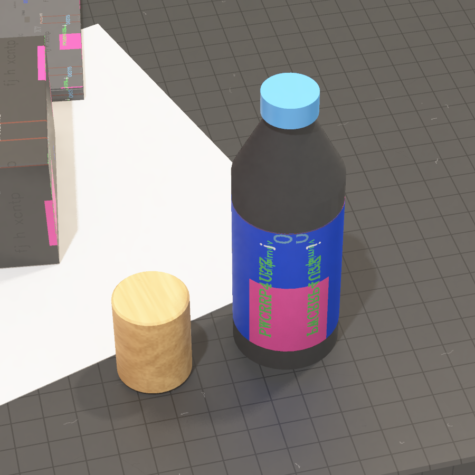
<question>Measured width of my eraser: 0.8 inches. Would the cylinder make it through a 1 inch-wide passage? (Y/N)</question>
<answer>N</answer>
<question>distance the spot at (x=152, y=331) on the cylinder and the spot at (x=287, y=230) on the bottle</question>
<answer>3.6 inches</answer>
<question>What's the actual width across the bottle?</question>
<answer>2.4 inches</answer>
